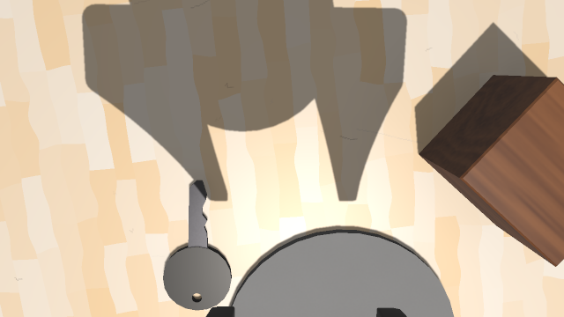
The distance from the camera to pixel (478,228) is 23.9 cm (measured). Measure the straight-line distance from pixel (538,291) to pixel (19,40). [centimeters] approx. 28.2cm
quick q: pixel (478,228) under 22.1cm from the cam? no
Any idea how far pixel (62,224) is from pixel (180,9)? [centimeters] approx. 11.8cm
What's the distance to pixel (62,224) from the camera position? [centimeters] approx. 23.2cm
